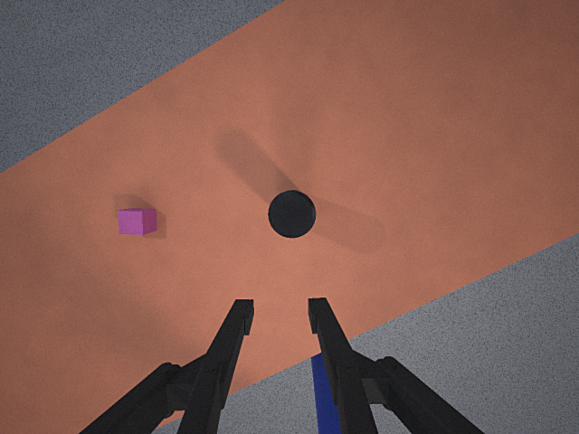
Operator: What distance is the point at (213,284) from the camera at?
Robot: 394 millimetres
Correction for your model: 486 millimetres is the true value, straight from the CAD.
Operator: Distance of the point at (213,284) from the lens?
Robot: 486 millimetres
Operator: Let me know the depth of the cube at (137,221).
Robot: 424 millimetres
